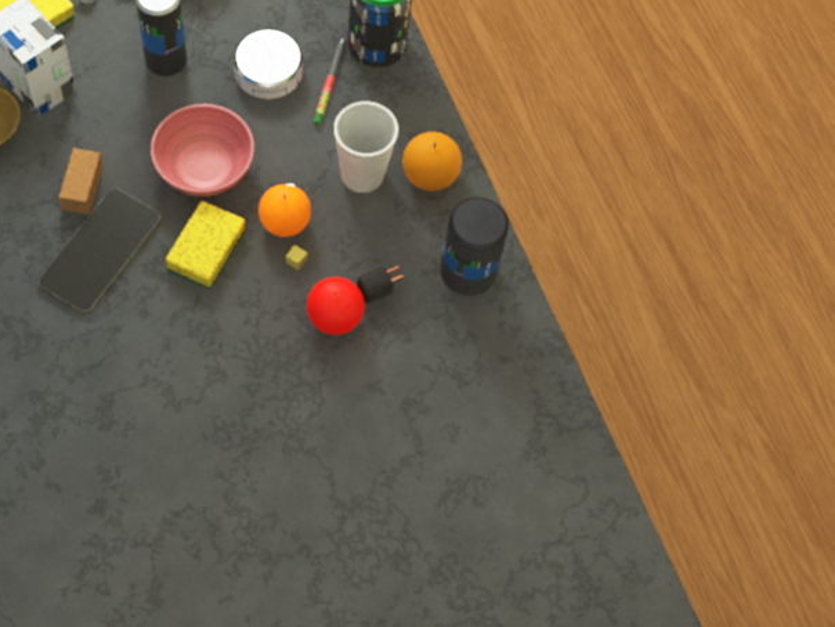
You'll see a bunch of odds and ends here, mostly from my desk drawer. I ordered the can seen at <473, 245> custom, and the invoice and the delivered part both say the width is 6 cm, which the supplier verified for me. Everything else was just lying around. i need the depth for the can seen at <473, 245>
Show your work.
True span = 6.0 cm, as given
Endpoints: (445, 240), (500, 251)
Apparent span = sqrt((500 - 445)**2 + (251 - 240)**2) = 56 px
Focal length ~ 1520 px
Depth = focal length * true span / apparent span = 1520 * 6.0 / 56 = 162.9 cm
